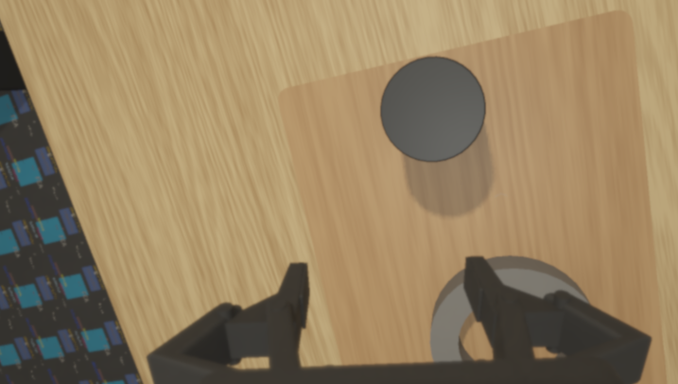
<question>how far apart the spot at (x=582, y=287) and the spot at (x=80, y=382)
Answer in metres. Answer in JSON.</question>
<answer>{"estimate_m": 1.908}</answer>
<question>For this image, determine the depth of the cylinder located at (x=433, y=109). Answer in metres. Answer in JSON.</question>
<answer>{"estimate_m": 0.253}</answer>
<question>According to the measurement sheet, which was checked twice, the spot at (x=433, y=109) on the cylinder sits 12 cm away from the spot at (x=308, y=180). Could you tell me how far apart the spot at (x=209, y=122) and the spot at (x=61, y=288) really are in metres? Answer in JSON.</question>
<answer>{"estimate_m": 1.493}</answer>
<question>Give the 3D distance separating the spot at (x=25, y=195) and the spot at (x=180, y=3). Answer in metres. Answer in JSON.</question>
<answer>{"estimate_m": 1.461}</answer>
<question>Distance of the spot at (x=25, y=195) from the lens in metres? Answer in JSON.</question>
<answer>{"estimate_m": 1.49}</answer>
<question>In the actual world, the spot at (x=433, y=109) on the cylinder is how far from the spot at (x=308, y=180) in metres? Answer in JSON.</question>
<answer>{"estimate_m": 0.12}</answer>
